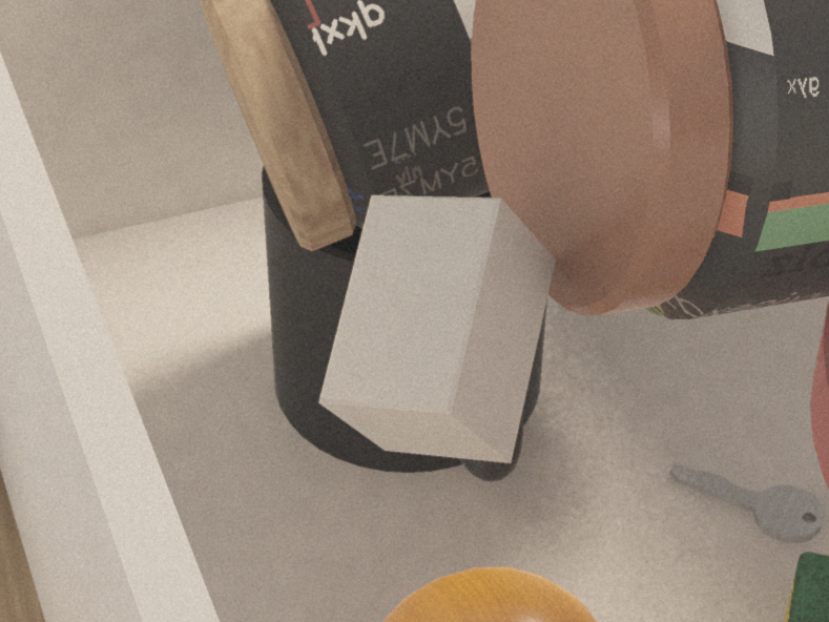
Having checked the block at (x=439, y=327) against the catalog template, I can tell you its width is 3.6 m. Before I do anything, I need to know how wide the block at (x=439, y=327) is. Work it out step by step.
3.6 m can't be right, so I'll go by the picture.
Distance from the camera ≈ 31.8 cm
Edges: (345, 303), (536, 345)
Apparent span = sqrt((536 - 345)^2 + (345 - 303)^2) = 196 px
Focal length ≈ 1780 px
Physical span = distance from the camera * apparent span / focal length = 31.8 * 196 / 1780 = 3.5 cm
